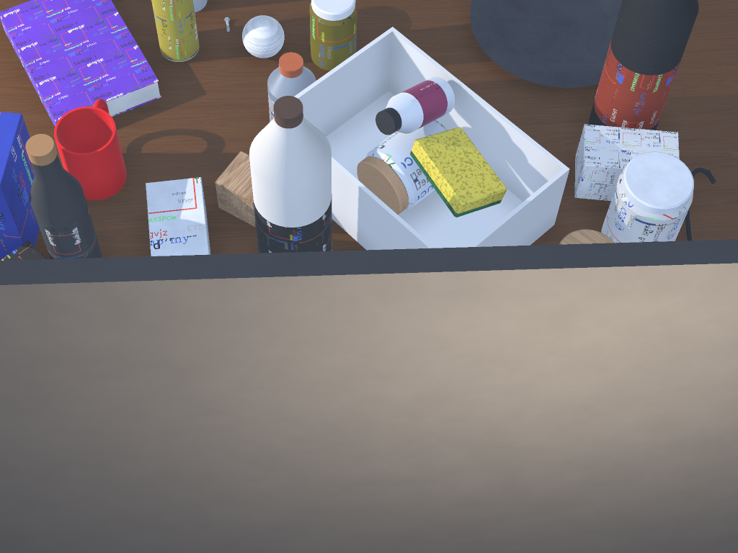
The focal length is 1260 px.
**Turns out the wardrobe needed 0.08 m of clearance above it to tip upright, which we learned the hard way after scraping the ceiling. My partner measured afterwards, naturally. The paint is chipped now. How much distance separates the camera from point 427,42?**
1.74 m.

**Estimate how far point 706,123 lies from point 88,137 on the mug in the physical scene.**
0.81 m.

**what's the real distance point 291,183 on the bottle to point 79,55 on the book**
0.5 m.

